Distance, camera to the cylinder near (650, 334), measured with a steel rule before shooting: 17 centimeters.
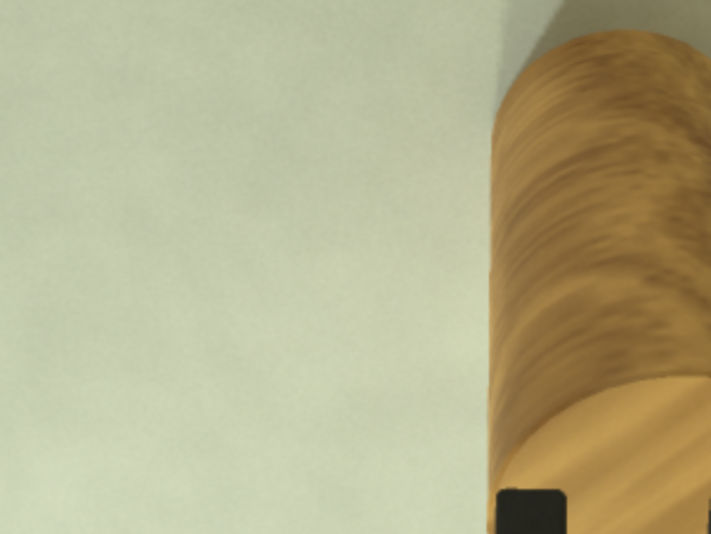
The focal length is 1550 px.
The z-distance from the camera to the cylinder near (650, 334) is 17 centimeters.
